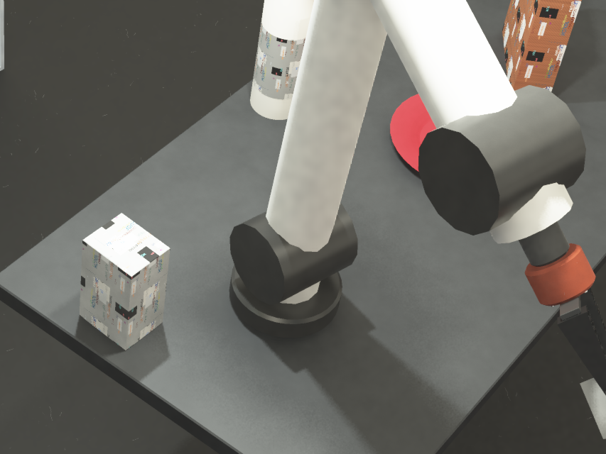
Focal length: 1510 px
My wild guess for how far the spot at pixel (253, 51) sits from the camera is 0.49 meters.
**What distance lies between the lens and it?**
About 3.49 meters.

